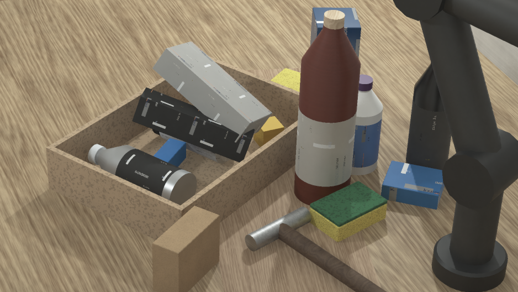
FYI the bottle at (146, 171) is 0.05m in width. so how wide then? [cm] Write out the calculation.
Real size ≈ 5.0 cm (as stated)
There's nothing to calculate: the width is 5.0 cm.
